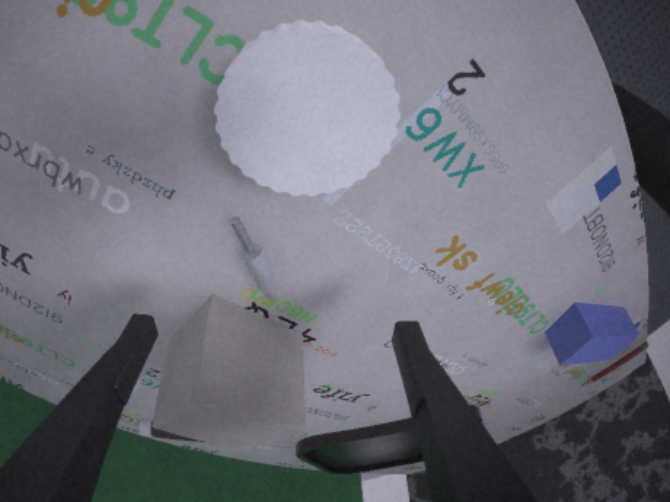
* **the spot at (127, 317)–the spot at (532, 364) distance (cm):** 32.4
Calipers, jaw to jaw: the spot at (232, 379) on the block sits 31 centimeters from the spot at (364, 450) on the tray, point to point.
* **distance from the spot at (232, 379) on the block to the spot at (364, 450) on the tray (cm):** 31
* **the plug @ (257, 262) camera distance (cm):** 12.5
